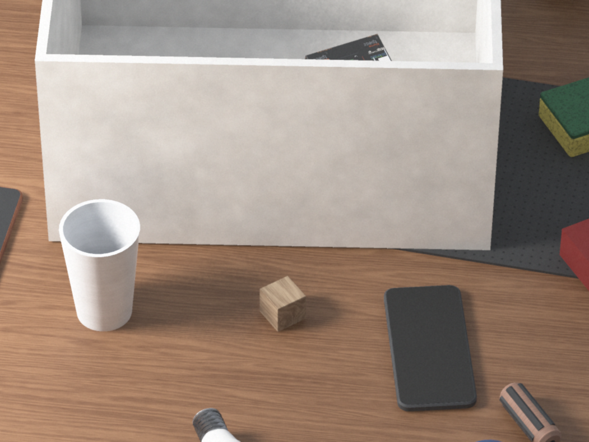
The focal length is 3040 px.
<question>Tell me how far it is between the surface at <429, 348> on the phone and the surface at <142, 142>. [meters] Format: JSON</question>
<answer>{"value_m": 0.31}</answer>
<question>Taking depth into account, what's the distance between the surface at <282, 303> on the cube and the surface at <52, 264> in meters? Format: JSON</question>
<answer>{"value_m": 0.22}</answer>
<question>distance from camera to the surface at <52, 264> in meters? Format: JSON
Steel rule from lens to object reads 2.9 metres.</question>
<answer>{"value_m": 2.9}</answer>
